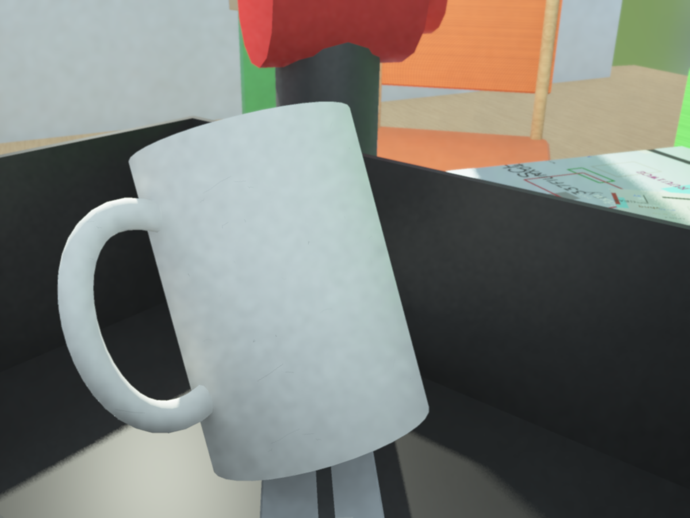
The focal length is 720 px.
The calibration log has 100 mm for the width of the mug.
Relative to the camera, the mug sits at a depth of 207 mm.
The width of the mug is 100 mm.
